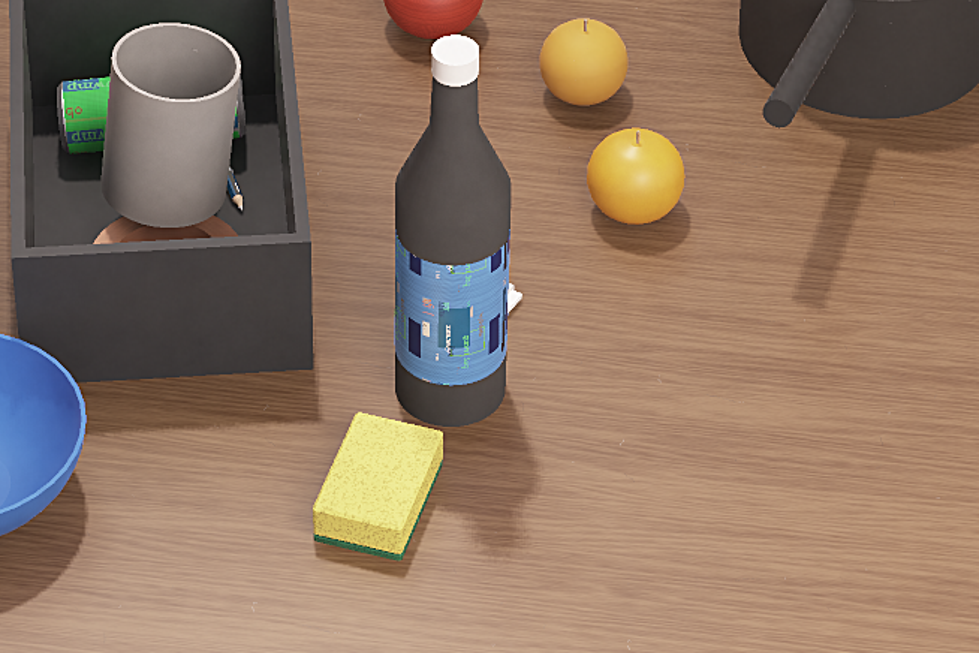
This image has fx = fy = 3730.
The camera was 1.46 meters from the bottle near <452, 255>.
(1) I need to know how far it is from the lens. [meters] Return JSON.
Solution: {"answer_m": 1.46}
